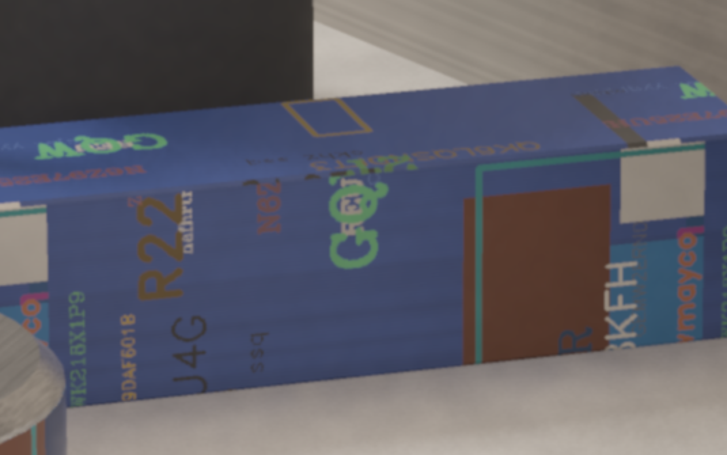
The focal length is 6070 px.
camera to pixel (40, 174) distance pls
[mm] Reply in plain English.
The depth is 1086 millimetres.

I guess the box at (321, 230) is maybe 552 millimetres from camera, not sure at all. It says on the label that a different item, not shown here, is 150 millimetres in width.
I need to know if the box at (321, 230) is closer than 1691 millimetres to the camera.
yes

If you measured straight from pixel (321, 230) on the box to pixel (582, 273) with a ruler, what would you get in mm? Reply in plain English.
Estimated: 51 millimetres.

